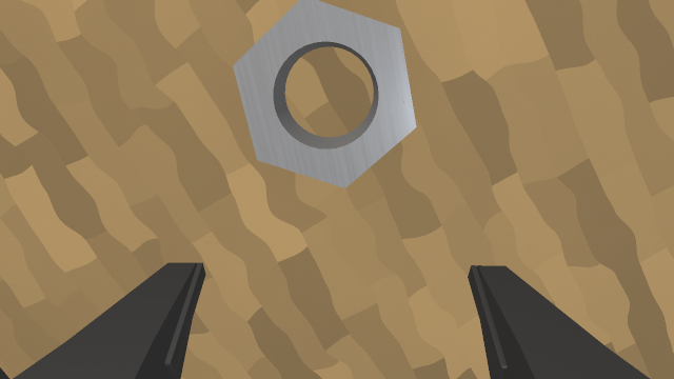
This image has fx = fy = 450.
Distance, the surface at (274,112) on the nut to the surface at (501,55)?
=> 2.5 inches.
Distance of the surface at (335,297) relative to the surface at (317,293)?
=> 0.2 inches.
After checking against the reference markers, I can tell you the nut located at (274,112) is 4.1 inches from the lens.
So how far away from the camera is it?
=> 4.1 inches.
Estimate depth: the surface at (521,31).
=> 4.6 inches.
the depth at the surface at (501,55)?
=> 4.7 inches.
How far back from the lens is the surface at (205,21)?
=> 4.7 inches.
